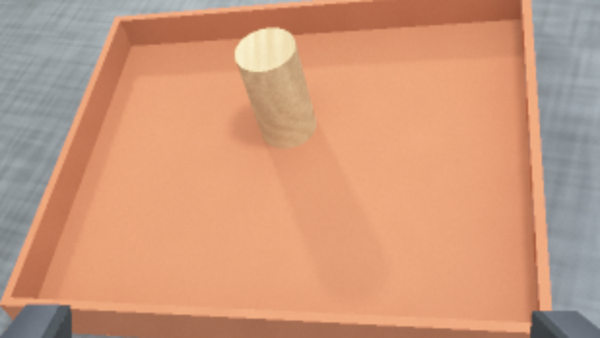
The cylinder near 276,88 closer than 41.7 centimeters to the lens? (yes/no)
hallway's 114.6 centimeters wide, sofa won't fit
Yes.
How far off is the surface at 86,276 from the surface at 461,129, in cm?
Approximately 18.4 centimeters.
